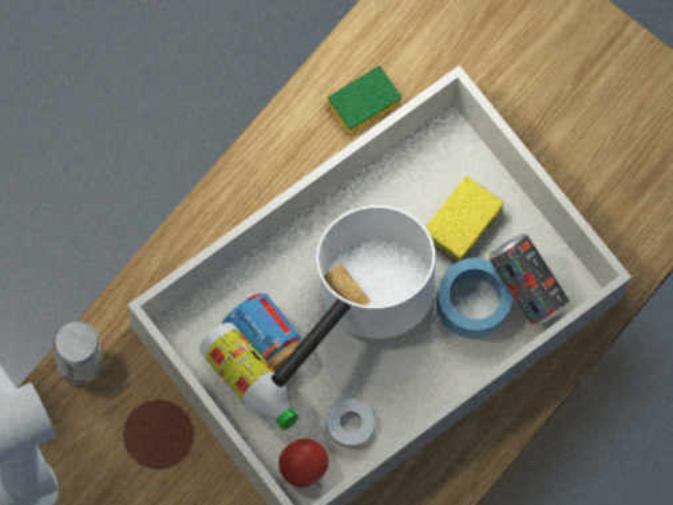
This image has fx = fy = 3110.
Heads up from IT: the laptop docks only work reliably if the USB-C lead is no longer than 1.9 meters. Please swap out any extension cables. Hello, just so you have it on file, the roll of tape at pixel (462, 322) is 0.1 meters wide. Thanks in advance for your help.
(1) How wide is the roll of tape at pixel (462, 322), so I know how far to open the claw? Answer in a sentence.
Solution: The true width of the roll of tape at pixel (462, 322) is 0.1 meters.
